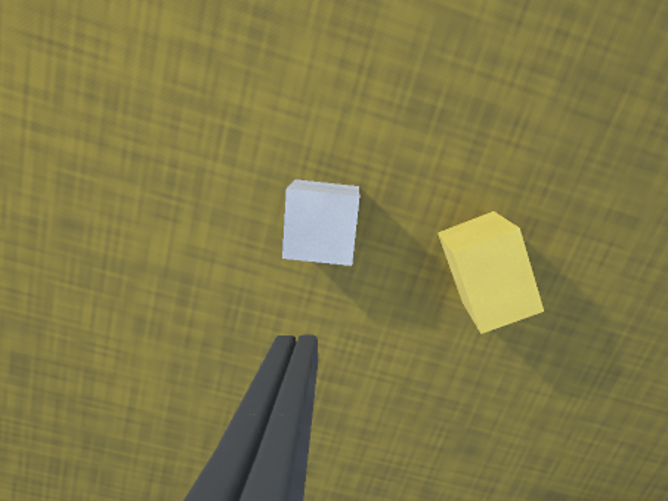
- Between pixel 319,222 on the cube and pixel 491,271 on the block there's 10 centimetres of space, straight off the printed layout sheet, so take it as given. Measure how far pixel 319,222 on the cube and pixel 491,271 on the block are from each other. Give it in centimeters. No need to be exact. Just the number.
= 10
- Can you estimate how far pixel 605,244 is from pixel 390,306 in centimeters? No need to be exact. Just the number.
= 15
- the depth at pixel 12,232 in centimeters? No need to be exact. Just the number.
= 31
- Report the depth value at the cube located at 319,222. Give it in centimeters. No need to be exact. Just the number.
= 25
